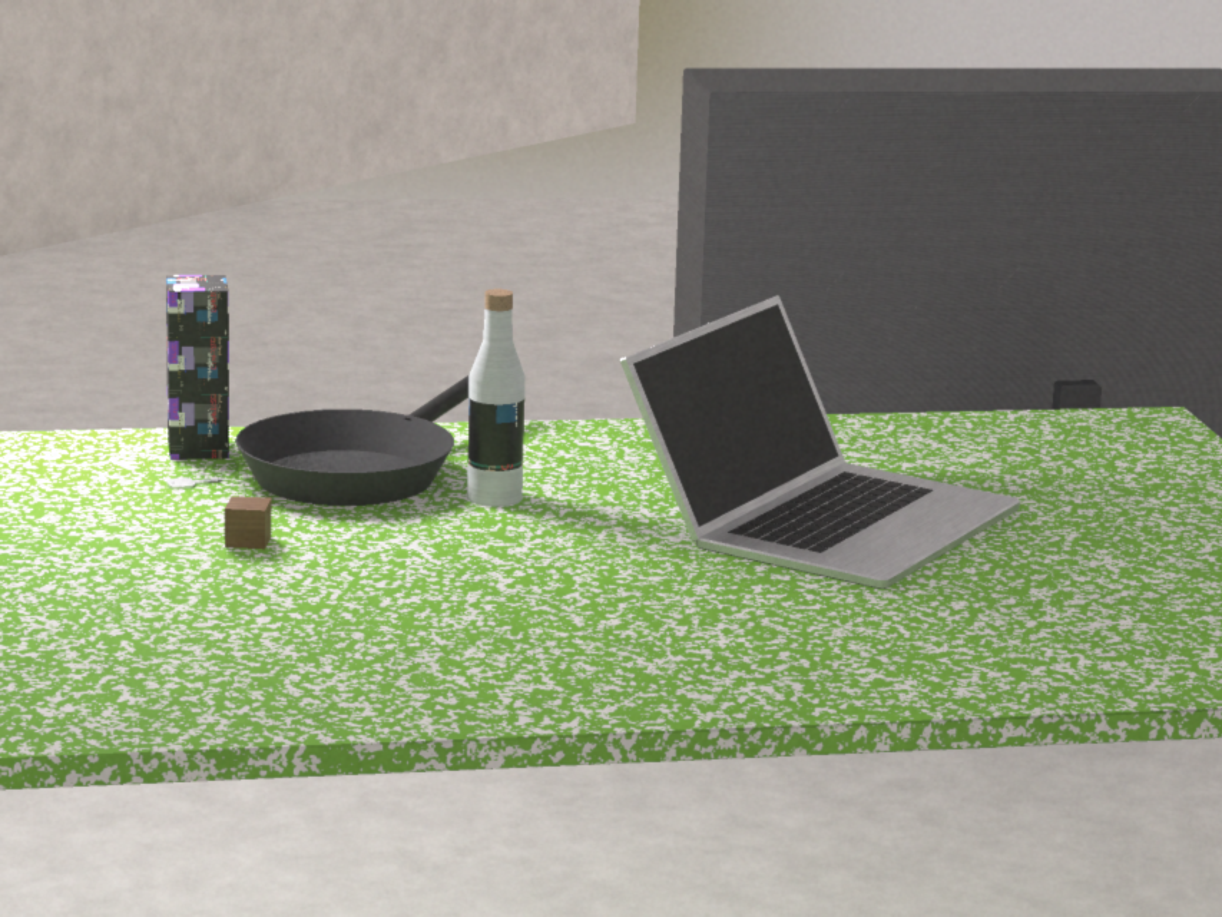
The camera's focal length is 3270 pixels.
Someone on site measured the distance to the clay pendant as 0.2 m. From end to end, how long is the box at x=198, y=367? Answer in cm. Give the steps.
Depth: about 364.0 cm
Edge pixels: (197, 275), (197, 459)
Apparent size = 459 - 275 = 184 px
True size = depth * apparent size / focal length = 364.0 * 184 / 3270 = 20.5 cm
